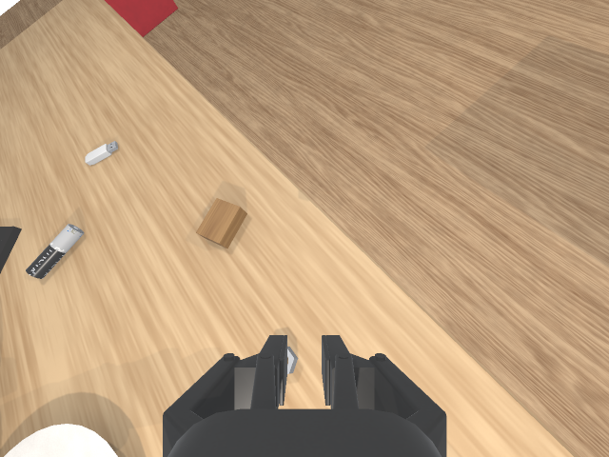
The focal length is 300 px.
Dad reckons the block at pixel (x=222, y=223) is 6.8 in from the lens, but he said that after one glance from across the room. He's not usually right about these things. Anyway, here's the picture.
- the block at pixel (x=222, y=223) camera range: 11.1 in
